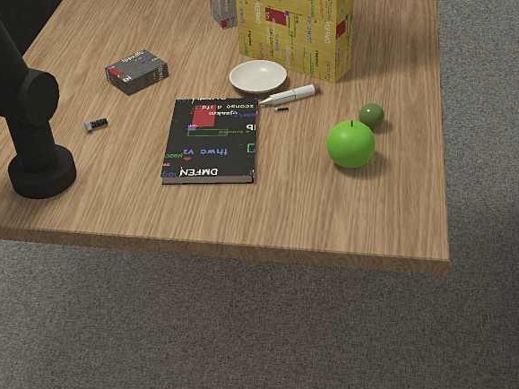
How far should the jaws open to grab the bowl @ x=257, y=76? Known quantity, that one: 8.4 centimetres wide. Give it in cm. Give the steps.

Actual size ≈ 8.4 cm (your figure)
Answer: 8.4 cm
